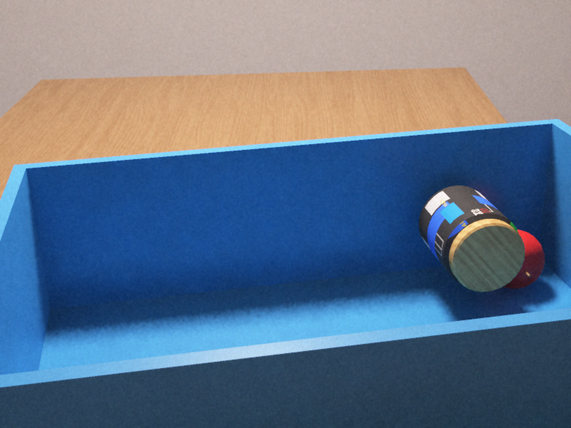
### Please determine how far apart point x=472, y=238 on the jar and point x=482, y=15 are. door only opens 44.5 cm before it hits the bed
approximately 267 cm

